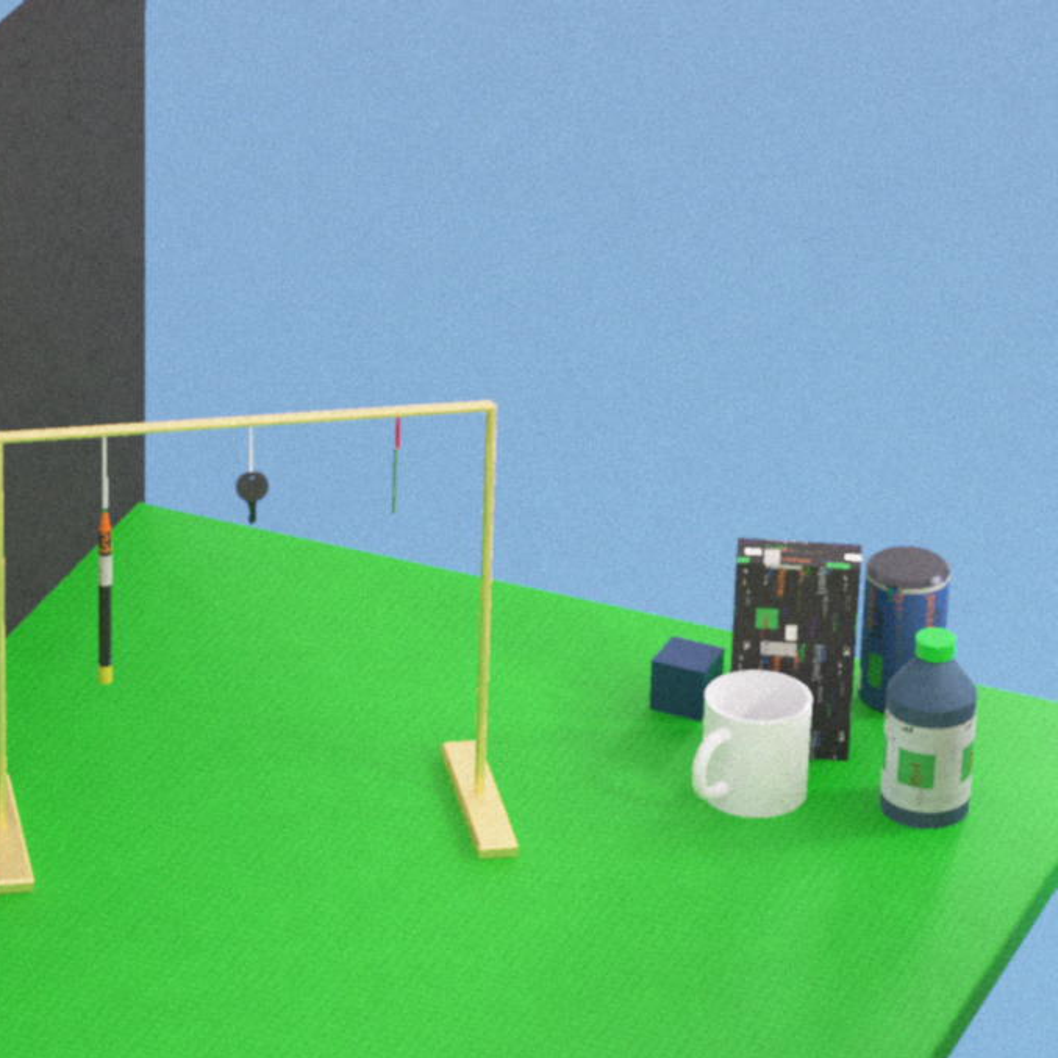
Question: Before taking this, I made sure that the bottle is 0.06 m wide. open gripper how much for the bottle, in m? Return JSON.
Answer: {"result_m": 0.06}

